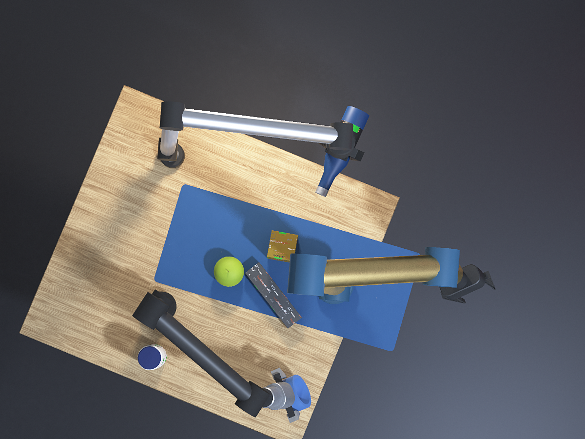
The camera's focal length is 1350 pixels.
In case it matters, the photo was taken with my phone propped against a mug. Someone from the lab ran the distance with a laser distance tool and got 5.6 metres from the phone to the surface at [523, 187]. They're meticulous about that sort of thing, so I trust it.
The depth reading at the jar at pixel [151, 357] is 4.4 metres.
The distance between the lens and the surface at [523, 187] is 5.6 metres.
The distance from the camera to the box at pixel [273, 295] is 4.55 metres.
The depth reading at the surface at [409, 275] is 3.83 metres.
